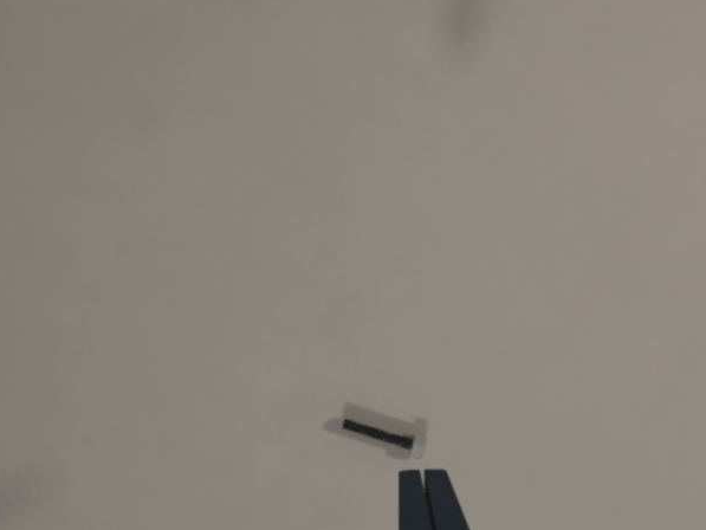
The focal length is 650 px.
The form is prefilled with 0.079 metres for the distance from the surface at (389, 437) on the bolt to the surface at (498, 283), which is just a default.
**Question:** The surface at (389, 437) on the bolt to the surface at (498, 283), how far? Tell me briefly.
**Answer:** About 0.069 metres, straight-line.

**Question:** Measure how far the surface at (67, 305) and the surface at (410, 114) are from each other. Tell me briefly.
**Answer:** About 0.149 metres apart.

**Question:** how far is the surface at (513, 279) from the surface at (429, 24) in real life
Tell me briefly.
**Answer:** ~0.097 metres

